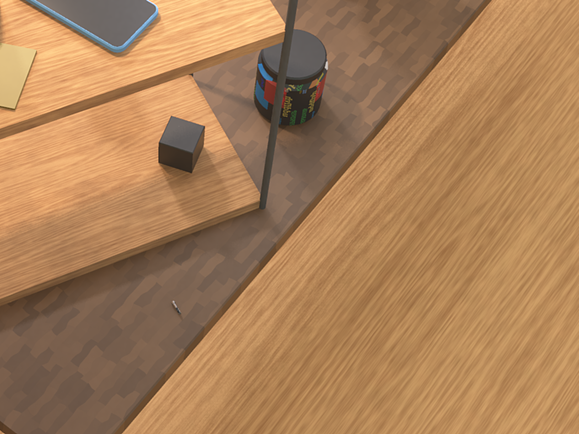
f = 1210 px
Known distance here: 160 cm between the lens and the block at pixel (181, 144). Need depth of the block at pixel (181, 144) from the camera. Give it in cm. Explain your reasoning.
Distance from the camera ≈ 160.0 cm (as stated)
There's nothing to calculate: the depth is 160.0 cm.
